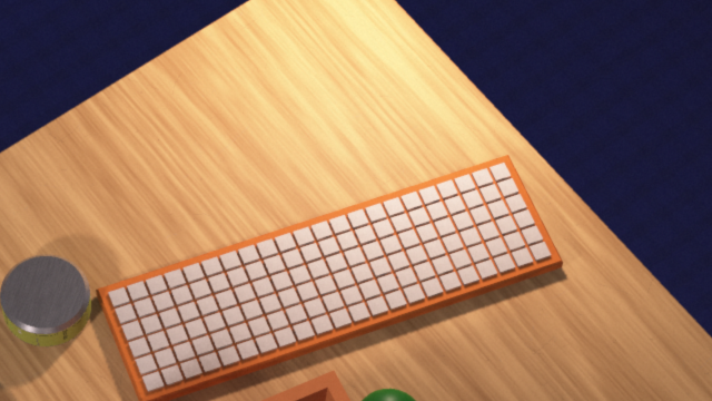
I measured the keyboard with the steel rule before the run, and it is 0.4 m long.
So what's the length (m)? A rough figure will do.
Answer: 0.4 m end to end.
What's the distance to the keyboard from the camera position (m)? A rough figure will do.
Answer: It's 1.7 m away.
